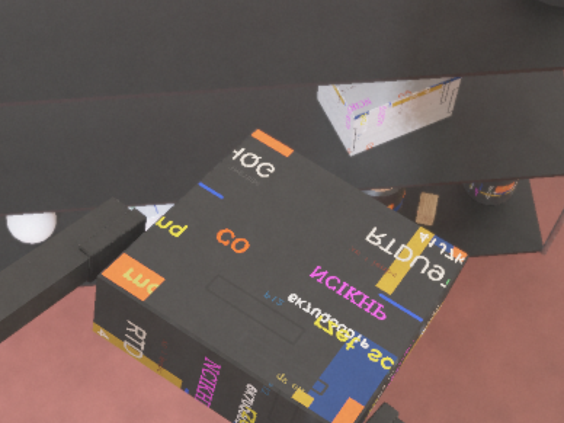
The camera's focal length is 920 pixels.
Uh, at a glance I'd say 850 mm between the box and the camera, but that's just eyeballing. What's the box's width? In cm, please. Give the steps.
Depth ≈ 25.4 cm
Edges: (163, 215), (397, 370)
Size in the image = sqrt((397 - 163)^2 + (370 - 215)^2) = 281 px
Actual size = depth * size in the image / focal length = 25.4 * 281 / 920 = 7.8 cm
